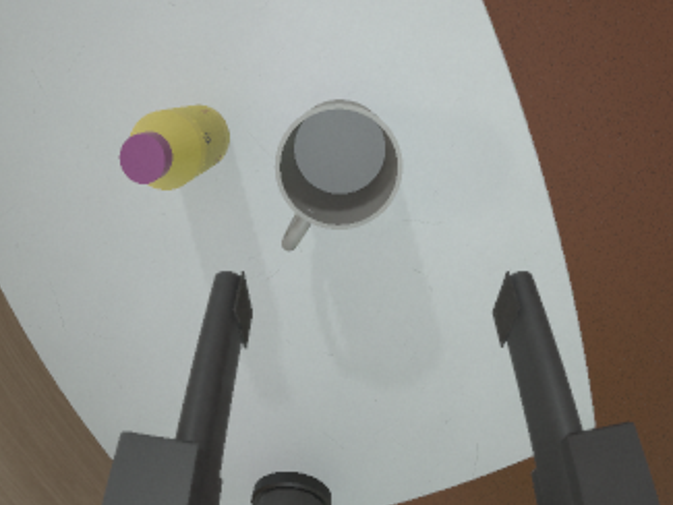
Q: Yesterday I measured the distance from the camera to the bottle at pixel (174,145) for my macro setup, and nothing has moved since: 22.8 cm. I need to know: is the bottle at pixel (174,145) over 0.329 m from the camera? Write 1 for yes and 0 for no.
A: 0
